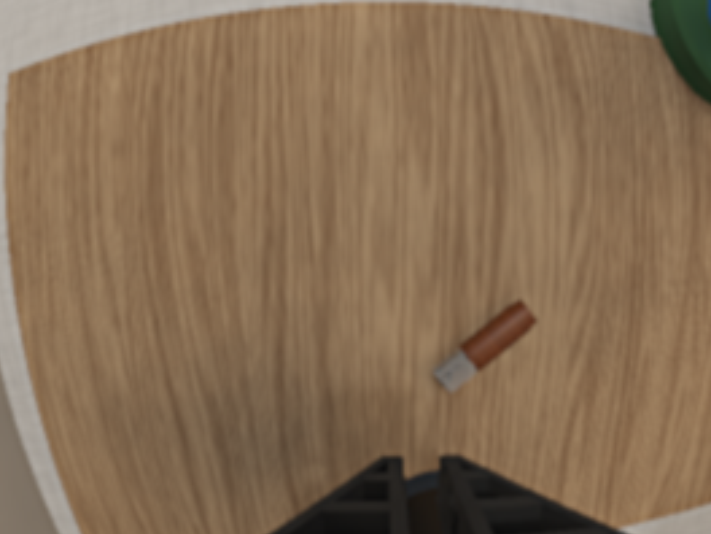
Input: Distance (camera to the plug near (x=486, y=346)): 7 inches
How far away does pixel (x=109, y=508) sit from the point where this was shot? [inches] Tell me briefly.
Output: It's 8 inches away.
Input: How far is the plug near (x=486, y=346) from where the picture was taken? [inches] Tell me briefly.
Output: It's 7 inches.
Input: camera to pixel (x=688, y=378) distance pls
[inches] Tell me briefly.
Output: It's 7.5 inches away.
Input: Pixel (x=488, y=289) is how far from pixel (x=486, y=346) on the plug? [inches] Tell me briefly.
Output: It comes to 1 inch.
